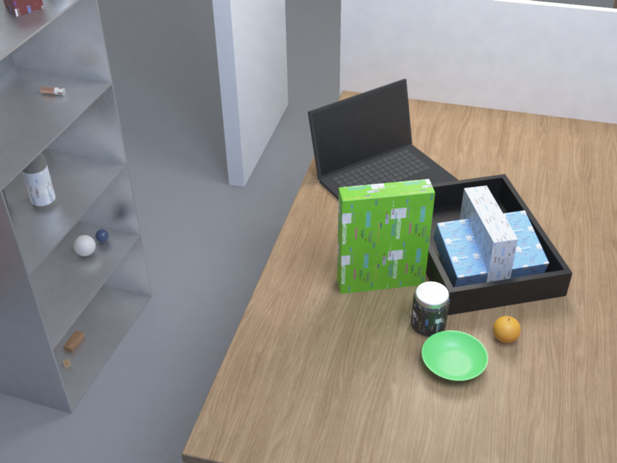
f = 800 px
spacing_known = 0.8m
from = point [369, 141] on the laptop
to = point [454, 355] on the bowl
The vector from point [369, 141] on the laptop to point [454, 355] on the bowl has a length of 0.8m.
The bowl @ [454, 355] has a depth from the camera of 1.8m.
